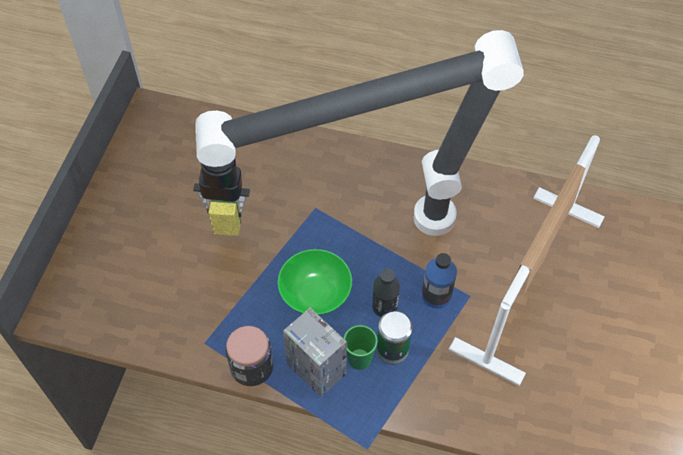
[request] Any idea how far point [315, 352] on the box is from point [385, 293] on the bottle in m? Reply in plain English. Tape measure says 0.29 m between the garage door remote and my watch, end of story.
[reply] As the crow flies, point [315, 352] on the box to point [385, 293] on the bottle is 0.22 m.
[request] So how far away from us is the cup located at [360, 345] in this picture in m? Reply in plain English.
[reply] Seen from the camera, the cup located at [360, 345] lies at a depth of 1.88 m.
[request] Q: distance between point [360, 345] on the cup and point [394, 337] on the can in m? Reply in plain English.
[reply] In the real scene, point [360, 345] on the cup and point [394, 337] on the can are separated by 0.12 m, point to point.
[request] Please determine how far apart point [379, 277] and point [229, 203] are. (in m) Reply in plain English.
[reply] Going straight from point [379, 277] to point [229, 203] covers 0.36 m.
